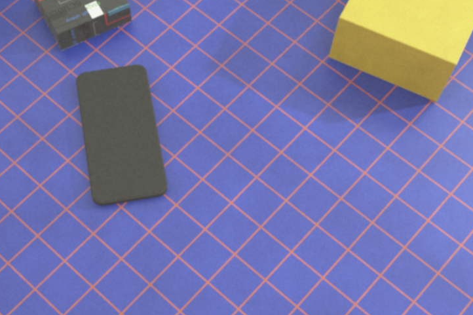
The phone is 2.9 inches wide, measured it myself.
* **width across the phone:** 2.9 inches
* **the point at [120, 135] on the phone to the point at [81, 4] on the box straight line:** 6.1 inches
